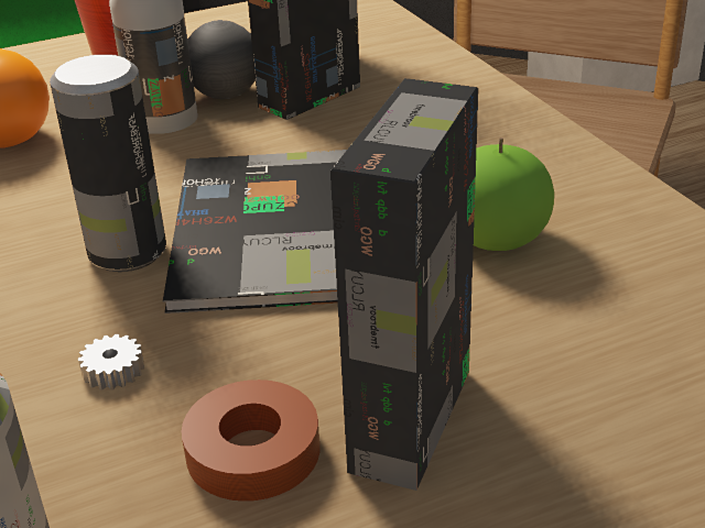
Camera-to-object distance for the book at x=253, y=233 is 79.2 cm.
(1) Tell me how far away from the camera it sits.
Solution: 79.2 cm
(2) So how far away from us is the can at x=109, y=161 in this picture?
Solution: 71.9 cm
